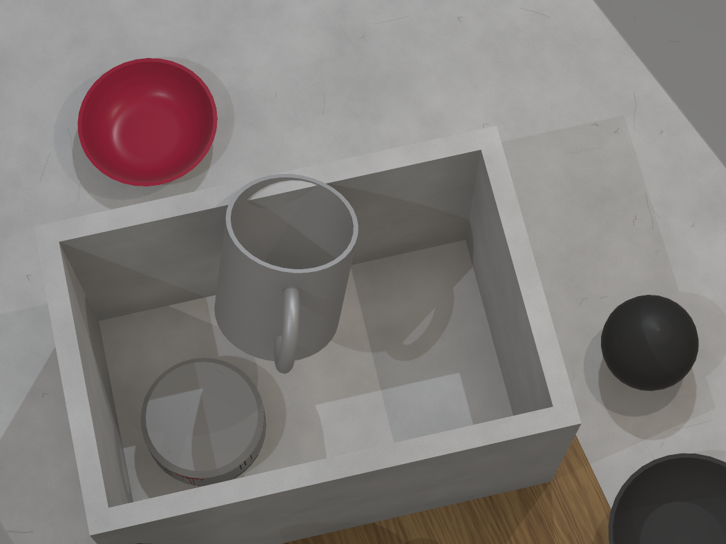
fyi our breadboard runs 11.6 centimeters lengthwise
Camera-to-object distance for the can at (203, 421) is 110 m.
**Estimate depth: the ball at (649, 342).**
About 112.7 centimeters.

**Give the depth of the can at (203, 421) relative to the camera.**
About 113.6 centimeters, going by the photo. Is 110 m a typo?

